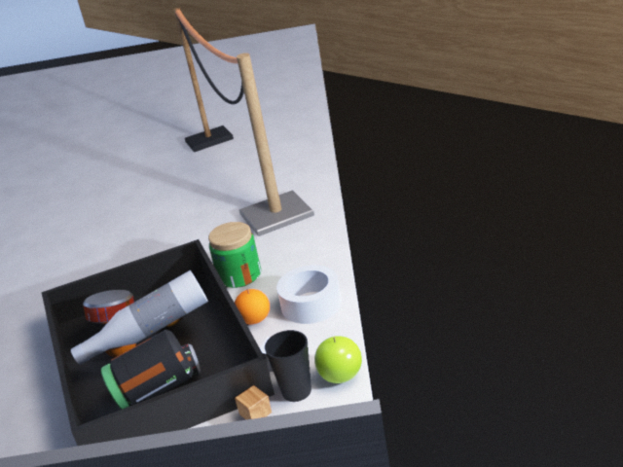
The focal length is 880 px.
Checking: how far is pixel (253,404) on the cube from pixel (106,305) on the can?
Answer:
34 centimeters
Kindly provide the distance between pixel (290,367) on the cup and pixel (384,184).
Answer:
253 centimeters
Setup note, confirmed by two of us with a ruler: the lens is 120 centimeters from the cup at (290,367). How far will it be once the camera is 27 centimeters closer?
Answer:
93 centimeters
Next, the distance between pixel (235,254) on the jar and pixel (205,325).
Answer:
13 centimeters
